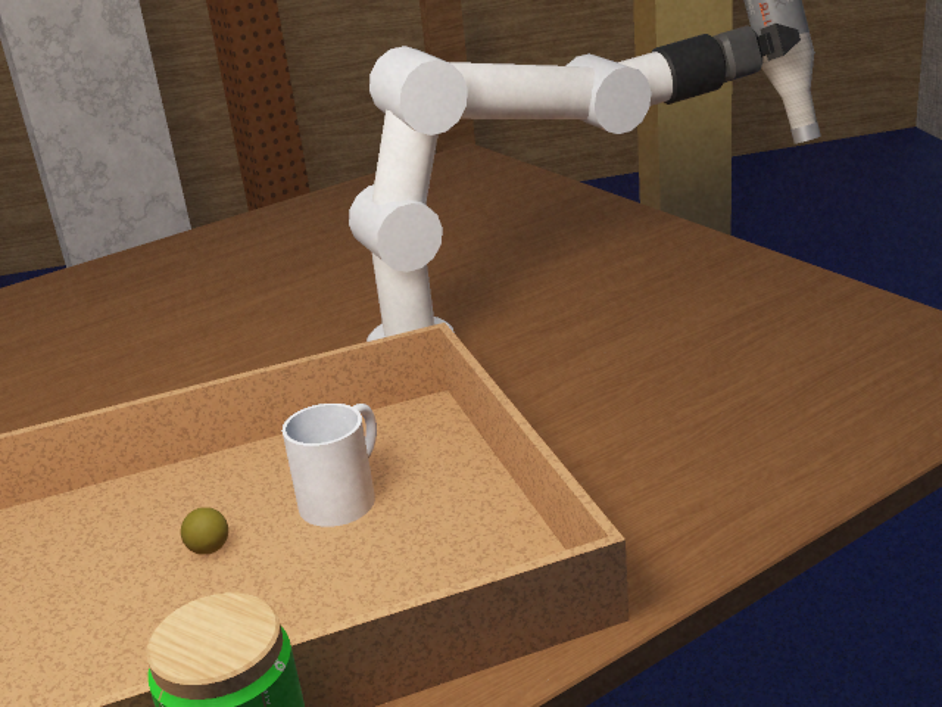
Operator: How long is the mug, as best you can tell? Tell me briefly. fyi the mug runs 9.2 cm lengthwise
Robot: It's 9.2 cm long.
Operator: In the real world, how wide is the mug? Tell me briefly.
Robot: 5.7 cm wide.
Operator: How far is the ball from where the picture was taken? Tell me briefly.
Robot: The camera is 82.2 cm from the ball.
